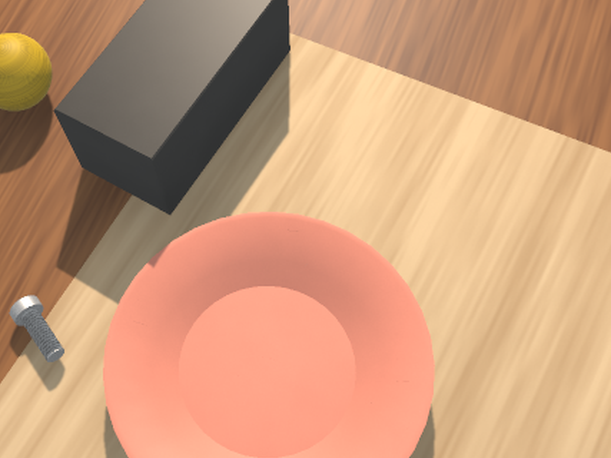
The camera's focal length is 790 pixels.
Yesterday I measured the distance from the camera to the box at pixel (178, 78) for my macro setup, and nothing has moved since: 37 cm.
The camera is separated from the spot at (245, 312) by 37.1 cm.
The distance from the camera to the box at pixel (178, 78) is 37 cm.
